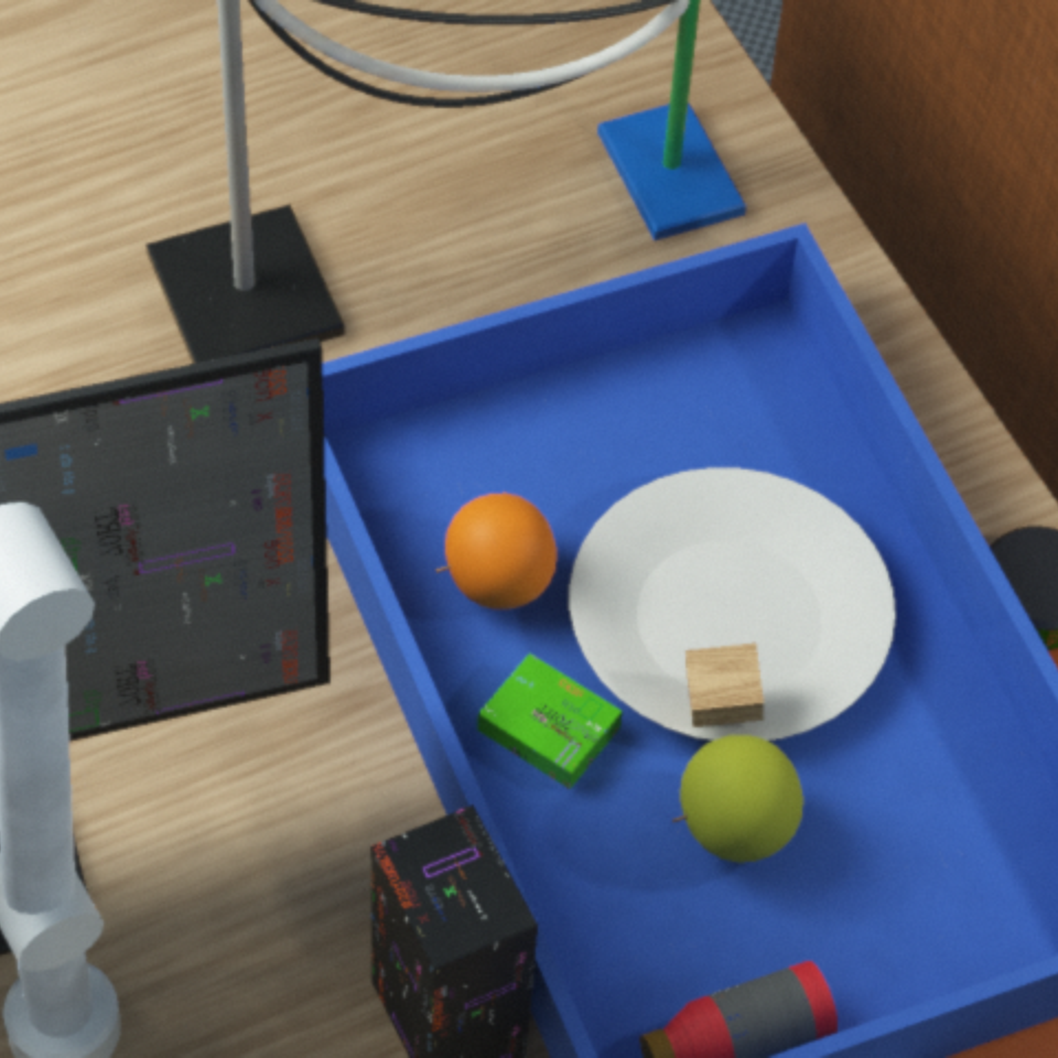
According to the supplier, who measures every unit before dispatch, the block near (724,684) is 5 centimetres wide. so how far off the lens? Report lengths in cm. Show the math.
Real span = 5.0 cm (given)
Edges: (688, 689), (758, 681)
Span in pixels = √((758 − 688)² + (689 − 681)²) = 70 px
Focal length ≈ 3190 px
Distance from the camera = focal length × real span / span in pixels = 3190 × 5.0 / 70 = 227.9 cm
